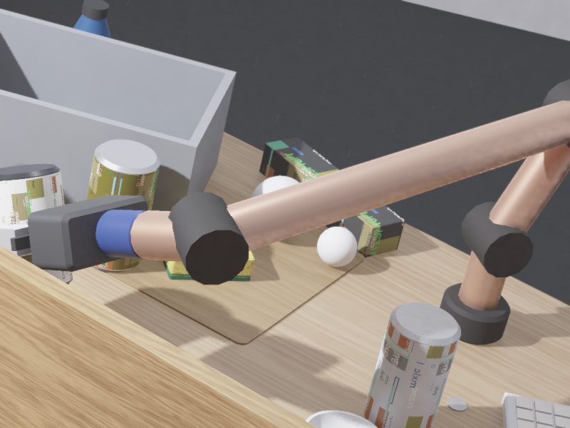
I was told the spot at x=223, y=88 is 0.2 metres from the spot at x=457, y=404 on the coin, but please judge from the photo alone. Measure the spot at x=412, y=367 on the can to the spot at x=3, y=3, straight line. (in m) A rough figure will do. 2.9 metres
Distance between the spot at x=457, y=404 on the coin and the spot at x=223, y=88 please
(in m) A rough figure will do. 0.5 metres
